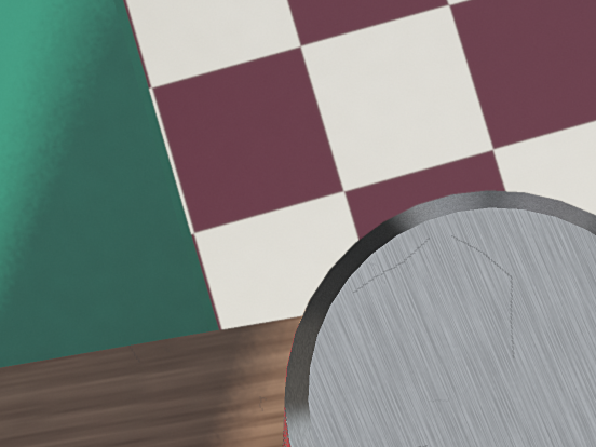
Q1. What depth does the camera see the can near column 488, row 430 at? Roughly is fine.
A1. 0.76 m

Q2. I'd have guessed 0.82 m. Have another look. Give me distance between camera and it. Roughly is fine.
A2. 0.76 m

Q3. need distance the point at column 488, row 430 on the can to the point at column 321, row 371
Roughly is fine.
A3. 0.03 m

